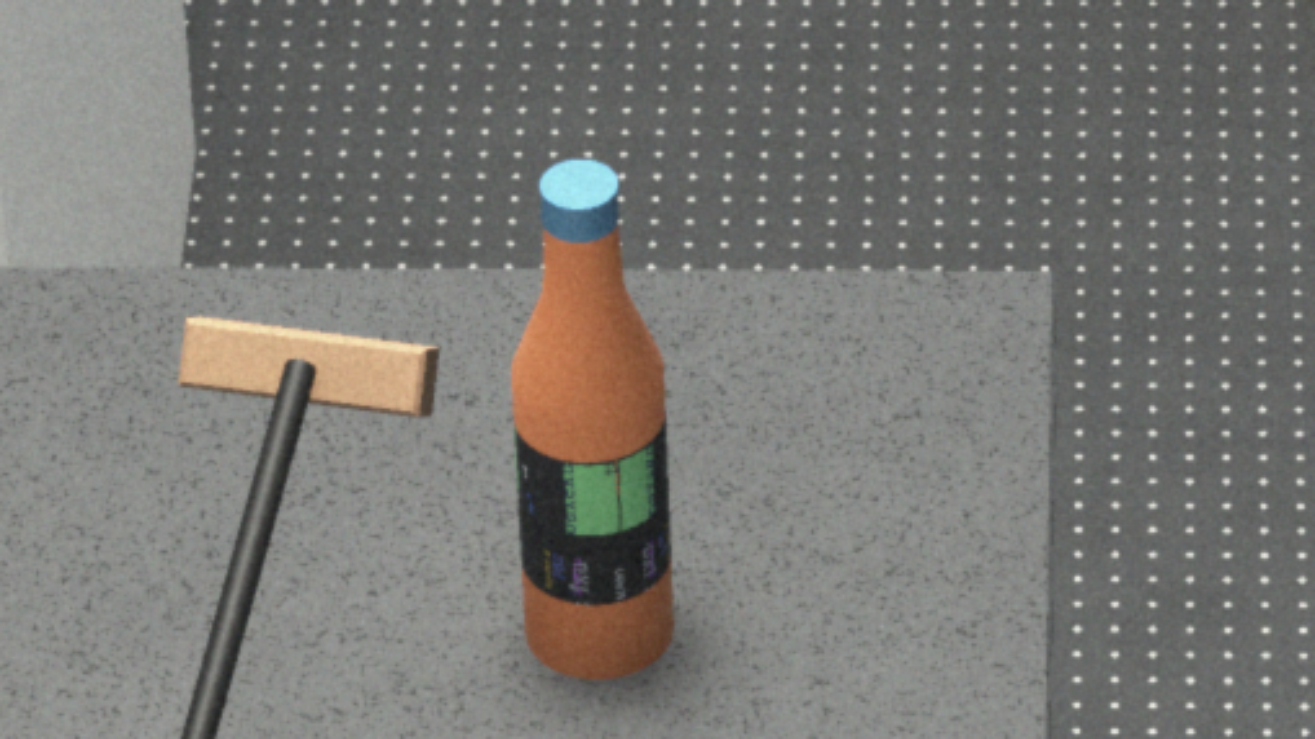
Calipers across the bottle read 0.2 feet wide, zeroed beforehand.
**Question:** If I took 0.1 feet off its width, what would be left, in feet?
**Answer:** 0.1 feet

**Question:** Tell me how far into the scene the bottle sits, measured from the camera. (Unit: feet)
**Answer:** approx. 11.7 feet

